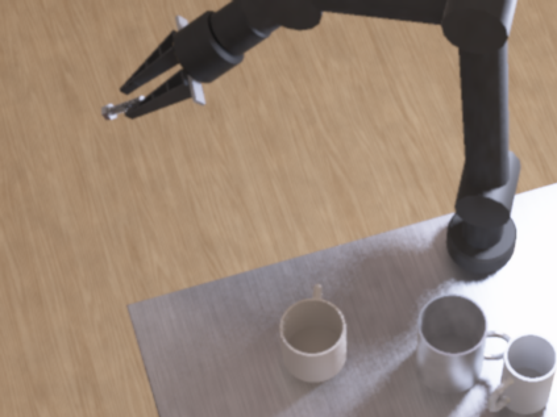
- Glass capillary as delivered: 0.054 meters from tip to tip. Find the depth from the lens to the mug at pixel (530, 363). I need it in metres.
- approximately 1.9 meters
